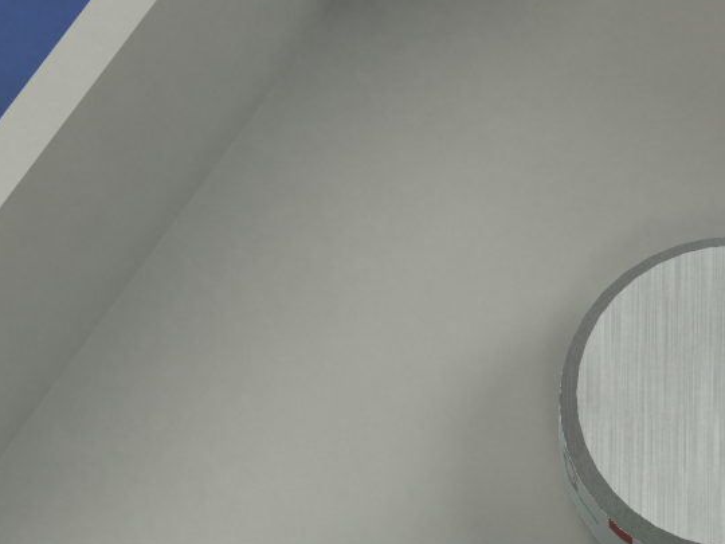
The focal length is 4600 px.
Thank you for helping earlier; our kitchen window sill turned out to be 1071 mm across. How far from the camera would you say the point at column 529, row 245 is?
~1150 mm.
